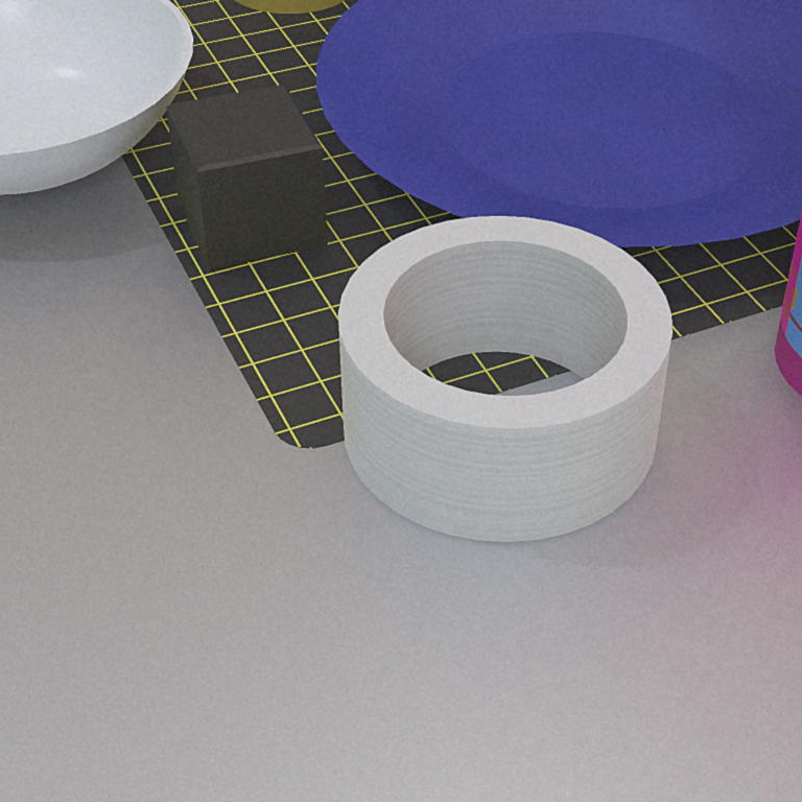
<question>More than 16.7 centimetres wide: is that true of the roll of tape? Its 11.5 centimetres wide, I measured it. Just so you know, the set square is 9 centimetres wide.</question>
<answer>no</answer>
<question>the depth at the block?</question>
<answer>63.2 centimetres</answer>
